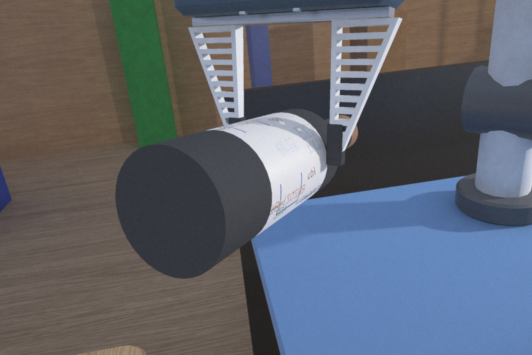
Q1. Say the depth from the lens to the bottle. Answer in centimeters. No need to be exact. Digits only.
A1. 17

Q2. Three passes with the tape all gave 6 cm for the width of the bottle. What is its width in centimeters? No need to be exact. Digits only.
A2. 6

